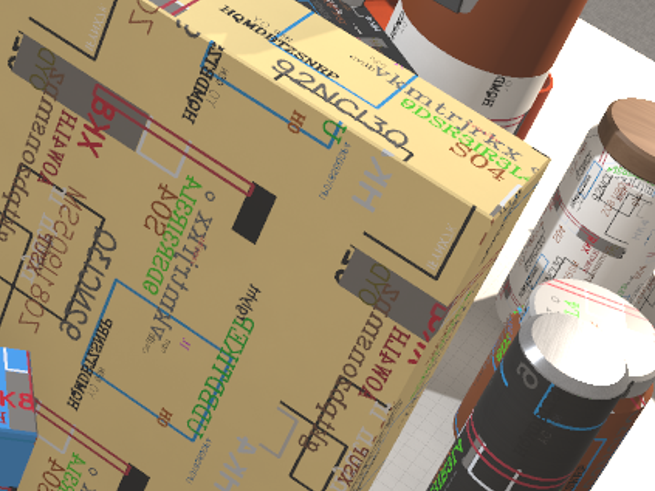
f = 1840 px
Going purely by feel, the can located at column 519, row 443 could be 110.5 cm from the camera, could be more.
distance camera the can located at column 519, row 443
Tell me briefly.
81.5 cm, roughly.
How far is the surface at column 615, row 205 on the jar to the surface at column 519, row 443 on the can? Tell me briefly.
Around 19.7 cm, point to point.
